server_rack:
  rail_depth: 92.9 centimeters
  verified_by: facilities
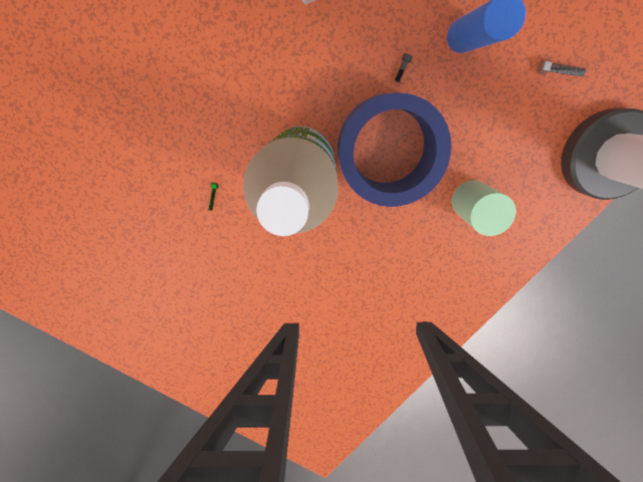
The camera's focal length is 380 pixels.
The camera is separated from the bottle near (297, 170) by 24.4 centimeters.
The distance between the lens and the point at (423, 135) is 38.7 centimeters.
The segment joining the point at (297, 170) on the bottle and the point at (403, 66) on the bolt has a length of 19 centimeters.
